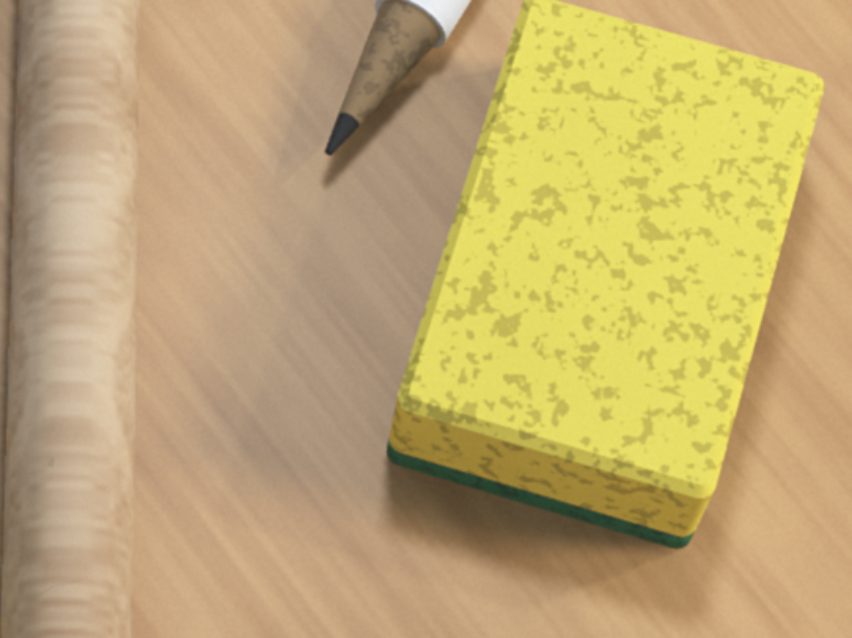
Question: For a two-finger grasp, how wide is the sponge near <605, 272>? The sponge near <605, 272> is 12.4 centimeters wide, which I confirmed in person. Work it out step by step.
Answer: Physical span = 12.4 cm (as stated)
No estimate is needed, so the answer is 12.4 cm.
